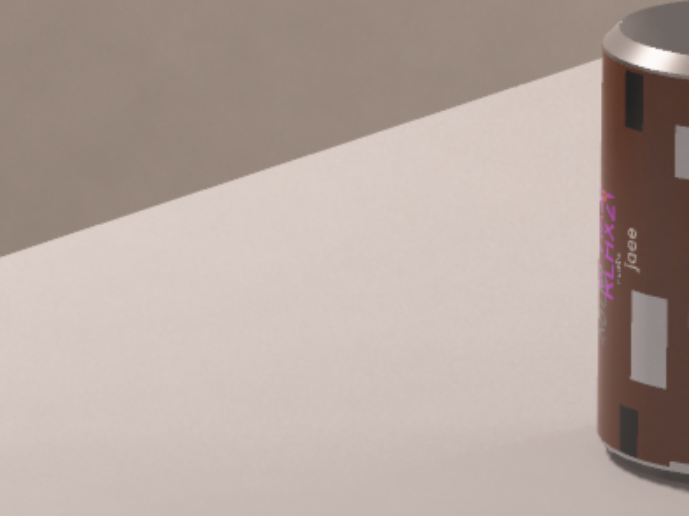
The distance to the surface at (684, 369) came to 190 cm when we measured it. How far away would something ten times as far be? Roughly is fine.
1900 cm
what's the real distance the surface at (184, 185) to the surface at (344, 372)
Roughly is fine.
380 cm
